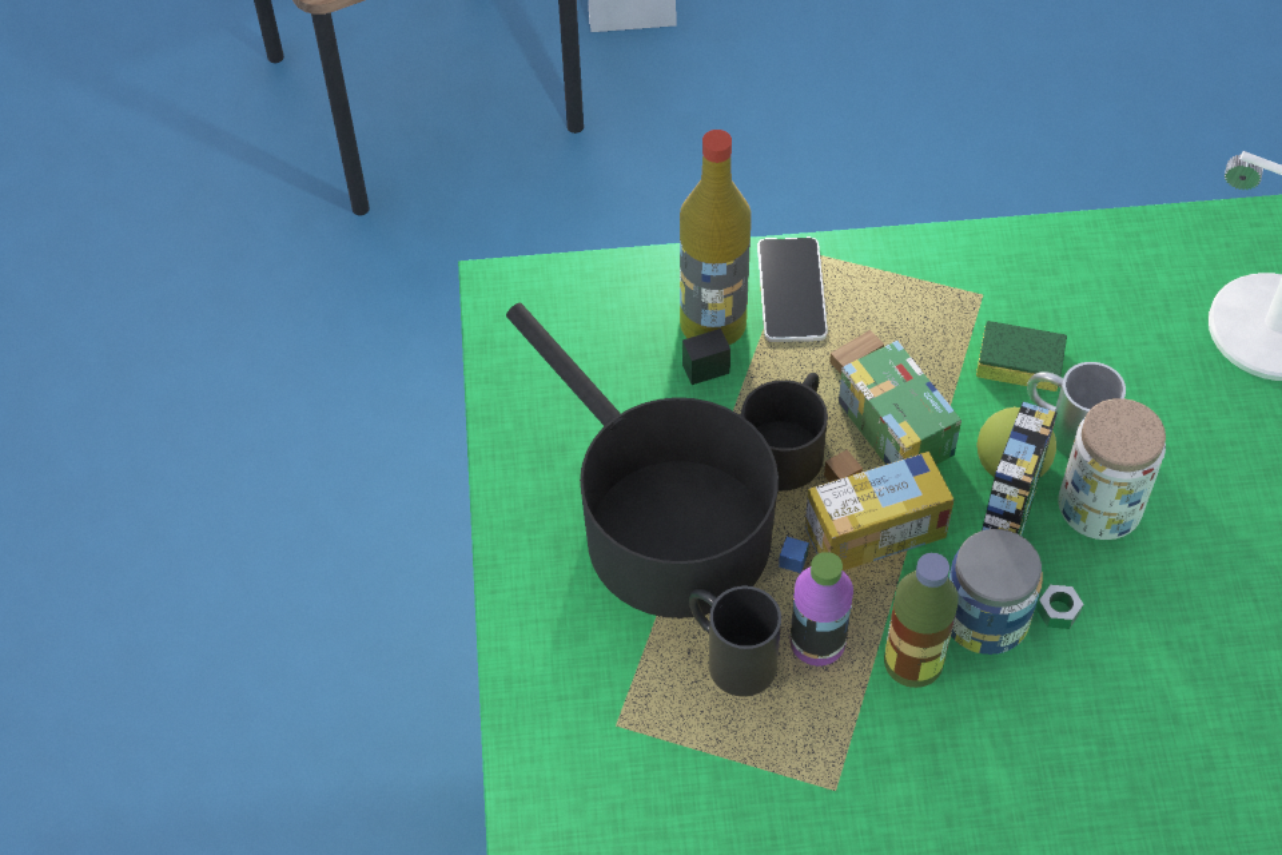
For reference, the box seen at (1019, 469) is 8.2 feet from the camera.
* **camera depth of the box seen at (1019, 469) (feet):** 8.2
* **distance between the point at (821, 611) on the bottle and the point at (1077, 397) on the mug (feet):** 1.9
